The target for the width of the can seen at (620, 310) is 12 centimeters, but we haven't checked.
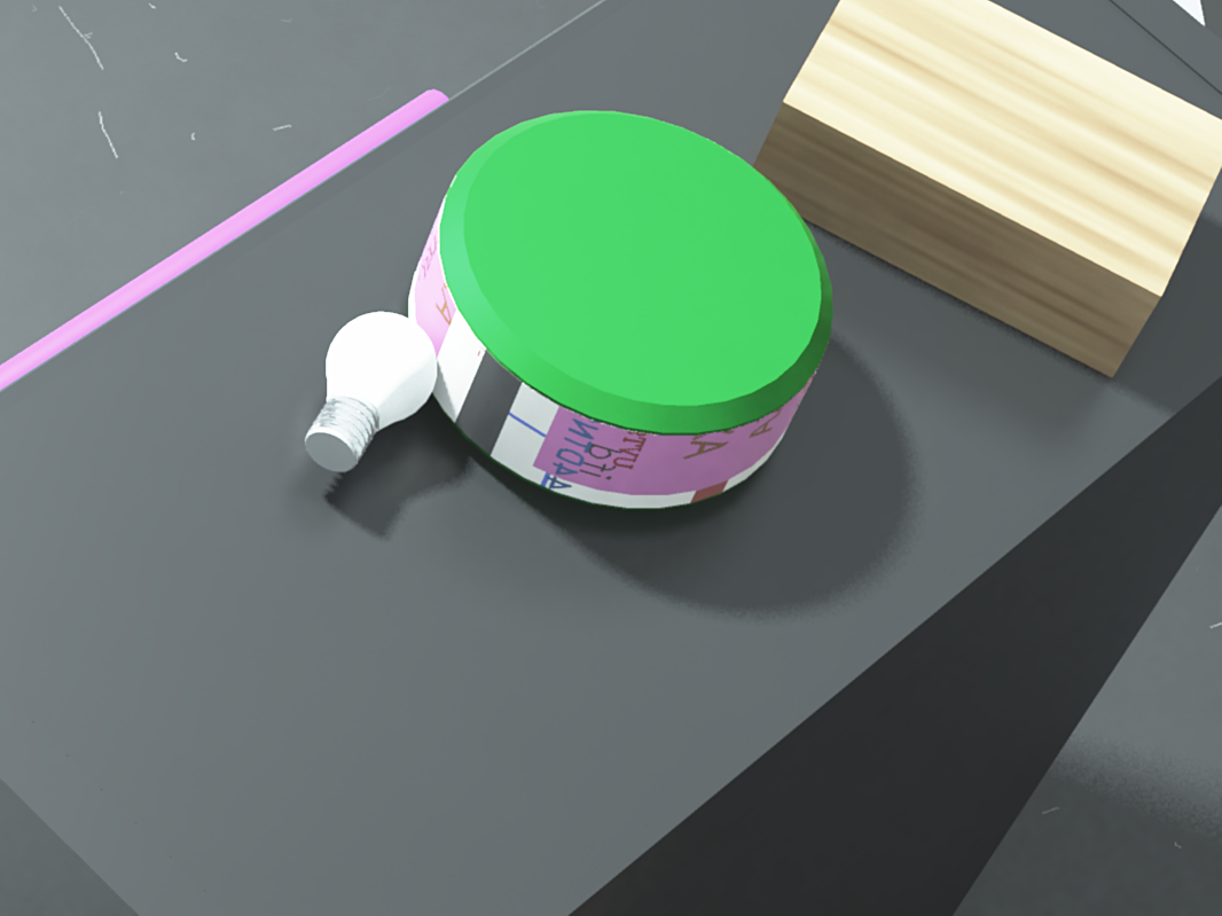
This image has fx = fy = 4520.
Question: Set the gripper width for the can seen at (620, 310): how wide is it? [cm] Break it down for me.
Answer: Depth ~ 92.7 cm
Edges: (432, 228), (804, 393)
Apparent size = sqrt((804 - 432)**2 + (393 - 228)**2) = 407 px
Actual size = depth * apparent size / focal length = 92.7 * 407 / 4520 = 8.3 cm
